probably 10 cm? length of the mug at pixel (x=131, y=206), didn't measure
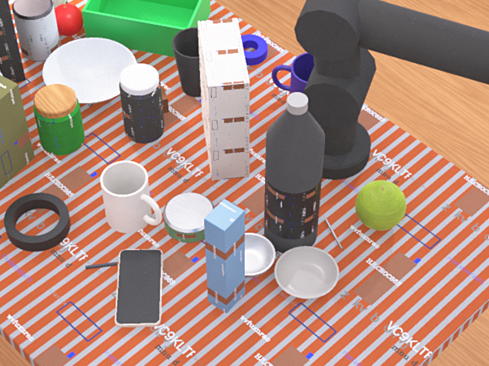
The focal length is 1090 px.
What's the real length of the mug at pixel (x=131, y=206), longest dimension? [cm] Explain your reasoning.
Distance: about 176.9 cm
Endpoints: (116, 162), (138, 230)
Apparent span = sqrt((138 - 116)^2 + (230 - 162)^2) = 71 px
Physical span = distance * apparent span / focal length = 176.9 * 71 / 1090 = 11.5 cm
